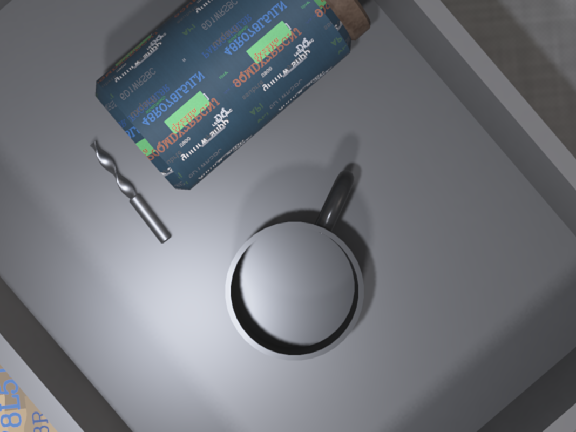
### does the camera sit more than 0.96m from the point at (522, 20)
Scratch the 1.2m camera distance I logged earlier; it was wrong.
yes

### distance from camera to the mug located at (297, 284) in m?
1.31

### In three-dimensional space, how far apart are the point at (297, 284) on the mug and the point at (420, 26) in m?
0.19

